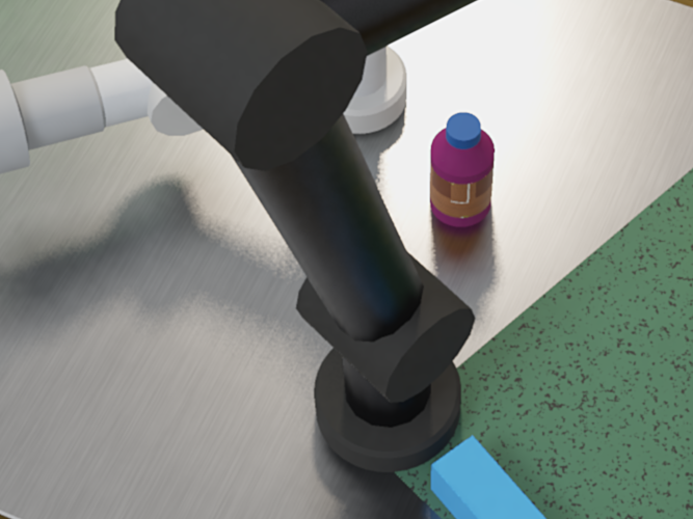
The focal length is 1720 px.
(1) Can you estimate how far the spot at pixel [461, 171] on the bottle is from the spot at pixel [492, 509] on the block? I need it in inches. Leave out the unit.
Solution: 11.6
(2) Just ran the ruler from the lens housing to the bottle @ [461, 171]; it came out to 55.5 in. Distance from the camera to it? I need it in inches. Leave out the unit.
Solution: 55.5
